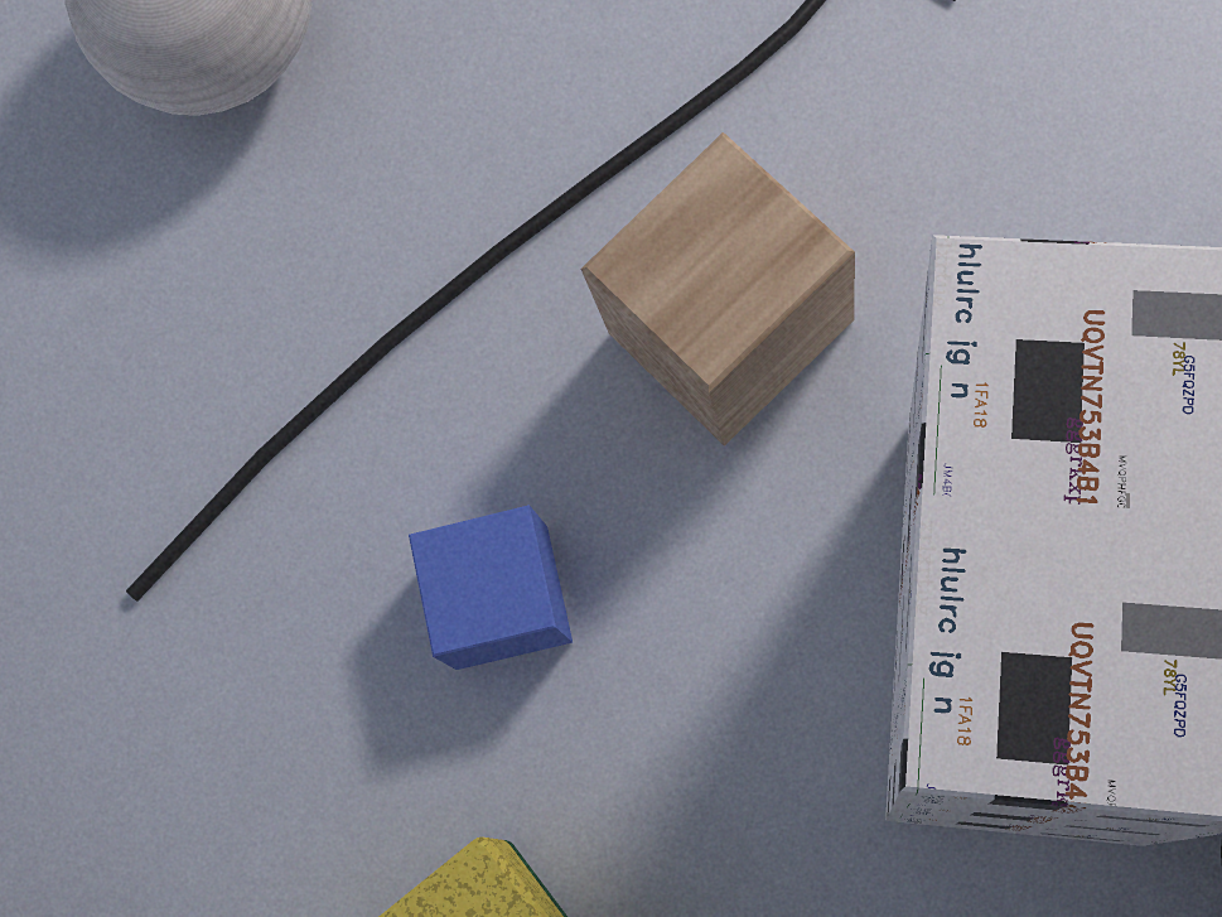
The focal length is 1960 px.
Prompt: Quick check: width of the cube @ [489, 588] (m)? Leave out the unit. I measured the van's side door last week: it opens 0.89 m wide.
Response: 0.034

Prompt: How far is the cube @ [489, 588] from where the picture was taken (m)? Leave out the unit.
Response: 0.484

